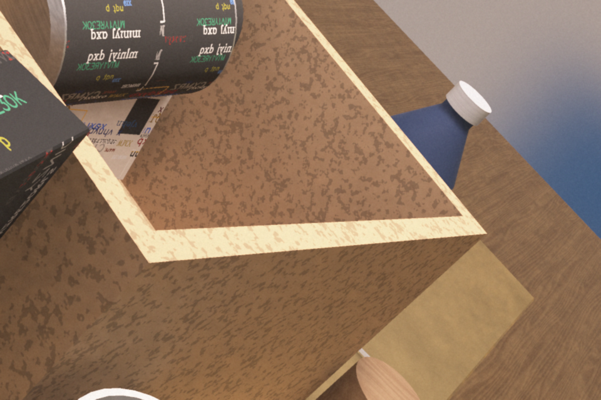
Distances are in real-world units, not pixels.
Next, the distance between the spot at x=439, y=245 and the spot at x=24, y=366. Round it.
10 inches
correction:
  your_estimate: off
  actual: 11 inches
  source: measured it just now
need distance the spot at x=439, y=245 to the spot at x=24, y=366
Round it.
11 inches
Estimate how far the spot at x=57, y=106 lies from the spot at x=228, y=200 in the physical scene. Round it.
14 inches
